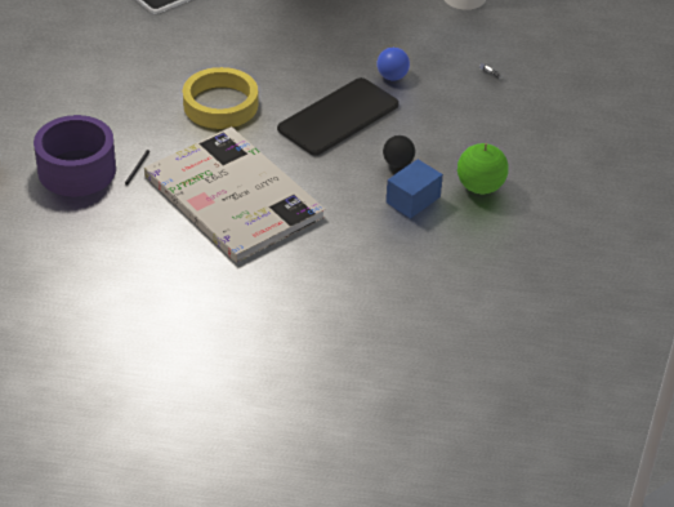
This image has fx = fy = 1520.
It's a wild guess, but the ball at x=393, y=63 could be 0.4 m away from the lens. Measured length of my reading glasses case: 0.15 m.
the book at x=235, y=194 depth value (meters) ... 1.8
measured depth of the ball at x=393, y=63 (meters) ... 2
